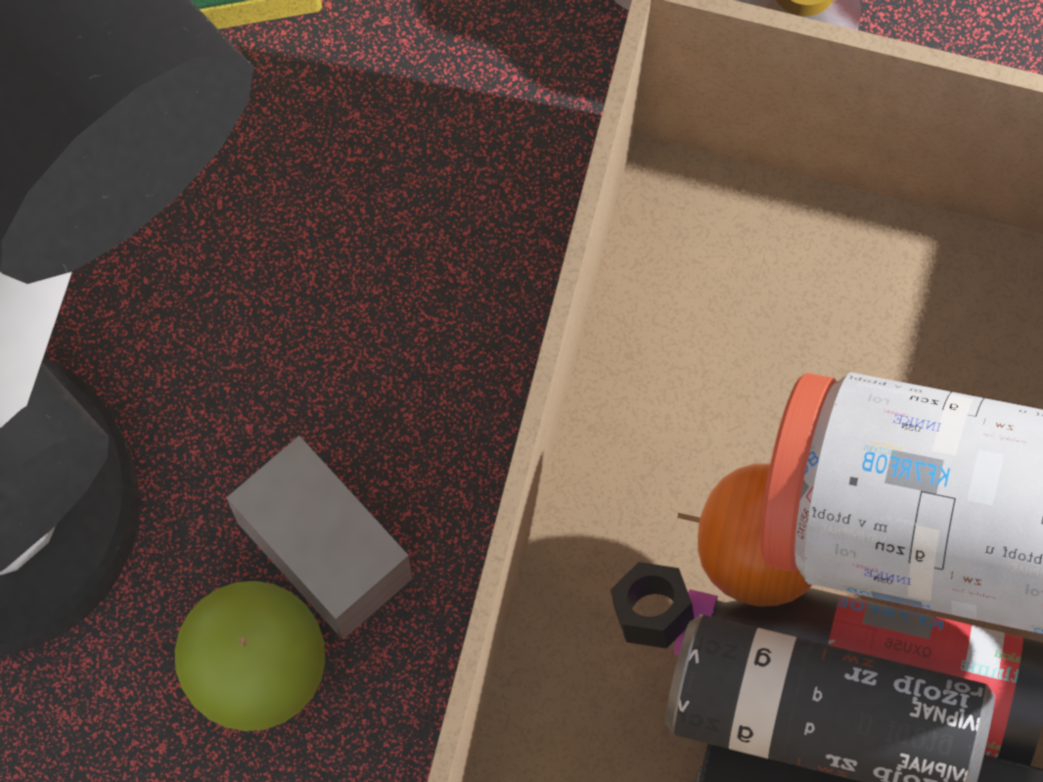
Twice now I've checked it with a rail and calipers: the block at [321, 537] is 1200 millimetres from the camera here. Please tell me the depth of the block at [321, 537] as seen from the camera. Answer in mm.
1200 millimetres
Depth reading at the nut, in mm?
1191 millimetres
